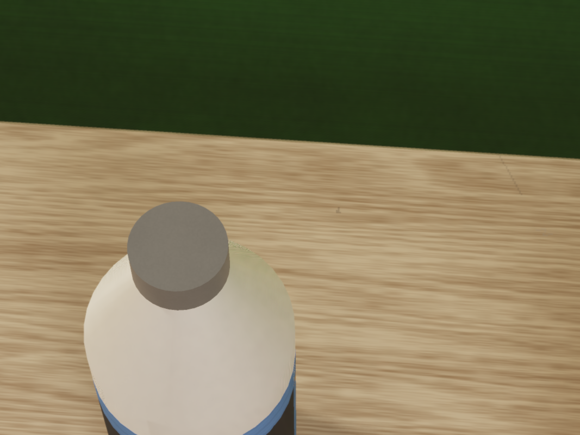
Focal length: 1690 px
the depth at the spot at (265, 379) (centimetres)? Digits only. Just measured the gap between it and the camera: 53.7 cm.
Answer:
53.7
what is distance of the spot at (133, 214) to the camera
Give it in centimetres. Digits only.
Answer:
72.2
